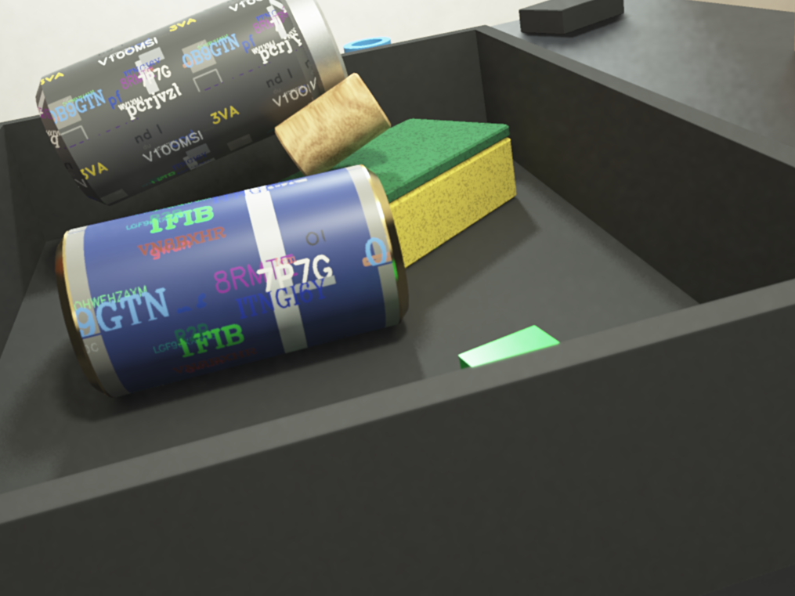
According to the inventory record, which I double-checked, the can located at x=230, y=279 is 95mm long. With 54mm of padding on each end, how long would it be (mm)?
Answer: 203mm
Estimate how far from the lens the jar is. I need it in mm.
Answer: 311mm
